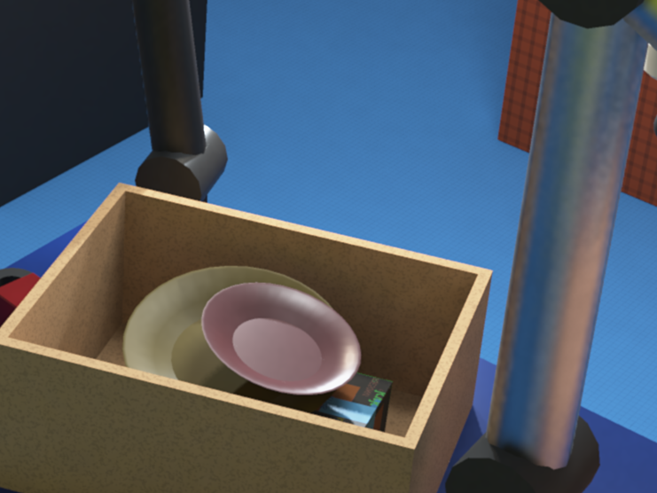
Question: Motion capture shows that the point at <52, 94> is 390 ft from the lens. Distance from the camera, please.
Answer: Roughly 11.2 ft. The 390 ft figure must have the wrong number or unit.

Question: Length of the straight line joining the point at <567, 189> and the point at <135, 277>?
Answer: Around 2.3 ft, point to point.

